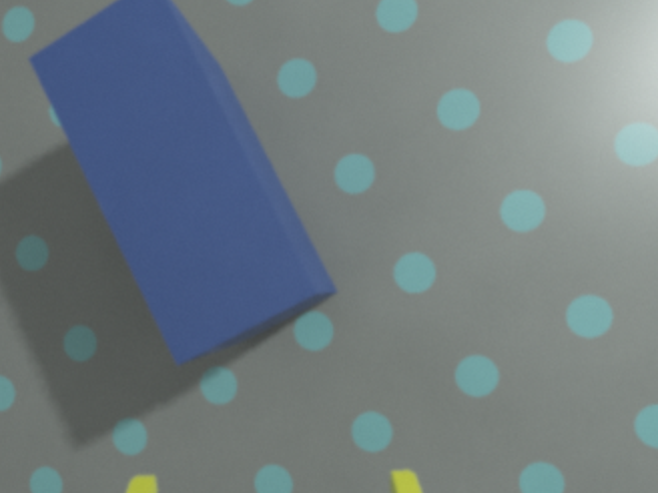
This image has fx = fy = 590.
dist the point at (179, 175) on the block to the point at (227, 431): 0.11 m
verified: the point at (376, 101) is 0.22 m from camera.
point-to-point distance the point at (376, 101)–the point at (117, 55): 0.1 m
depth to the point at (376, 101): 0.22 m
